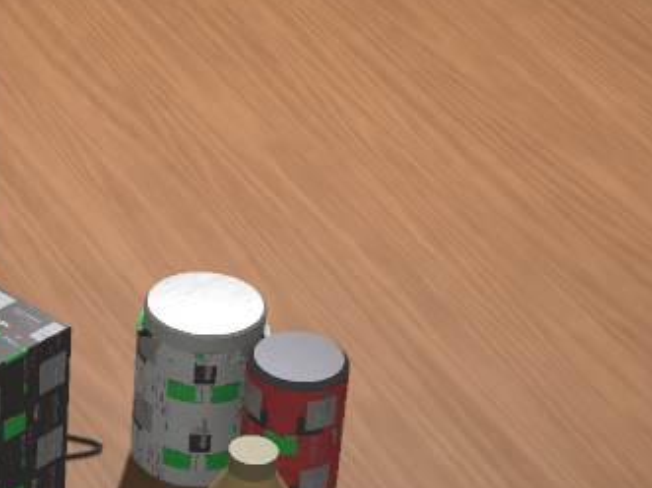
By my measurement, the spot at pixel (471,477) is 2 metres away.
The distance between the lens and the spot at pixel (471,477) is 2 metres.
